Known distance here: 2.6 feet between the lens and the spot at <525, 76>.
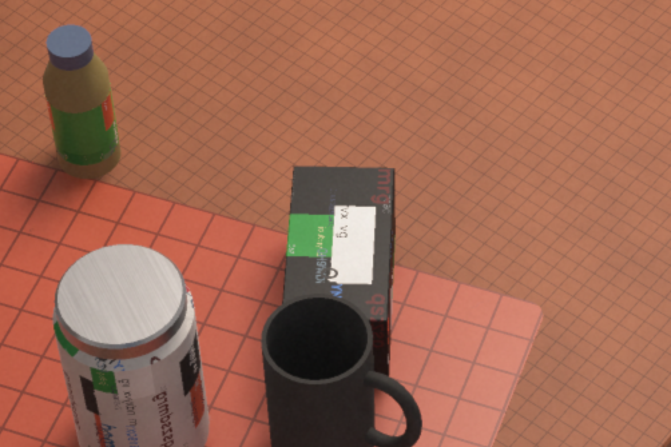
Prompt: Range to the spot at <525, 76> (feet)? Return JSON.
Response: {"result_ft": 2.6}

